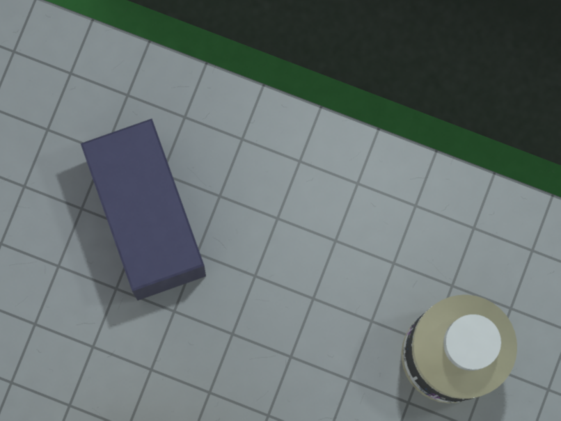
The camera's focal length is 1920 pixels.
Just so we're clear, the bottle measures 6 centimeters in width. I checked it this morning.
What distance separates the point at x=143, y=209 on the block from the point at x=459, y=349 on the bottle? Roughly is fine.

21 centimeters

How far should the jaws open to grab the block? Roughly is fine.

5 centimeters

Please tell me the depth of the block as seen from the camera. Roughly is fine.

116 centimeters

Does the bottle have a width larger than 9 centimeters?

no

